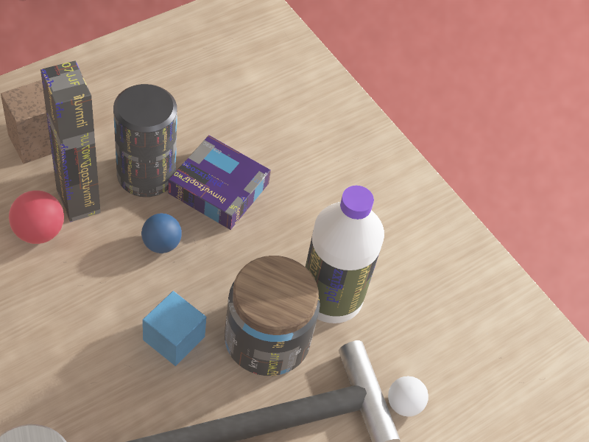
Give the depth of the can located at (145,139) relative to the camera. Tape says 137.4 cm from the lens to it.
137.4 cm

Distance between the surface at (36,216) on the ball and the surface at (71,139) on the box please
13 cm

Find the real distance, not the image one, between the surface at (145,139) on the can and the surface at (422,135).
151.5 cm

